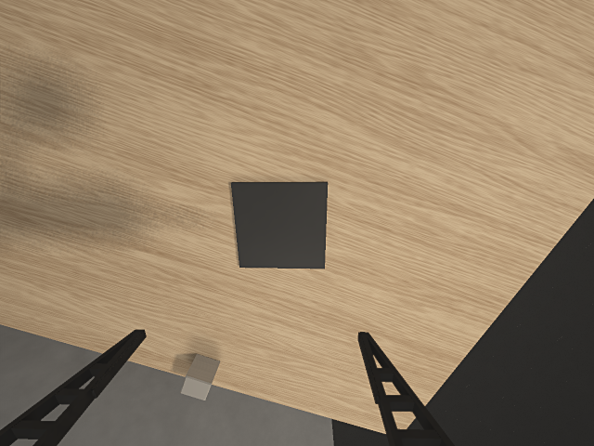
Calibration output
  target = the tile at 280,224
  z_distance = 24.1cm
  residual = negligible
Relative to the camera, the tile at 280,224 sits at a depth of 24.1cm.
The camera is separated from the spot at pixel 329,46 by 19.2cm.
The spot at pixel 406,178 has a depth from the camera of 22.4cm.
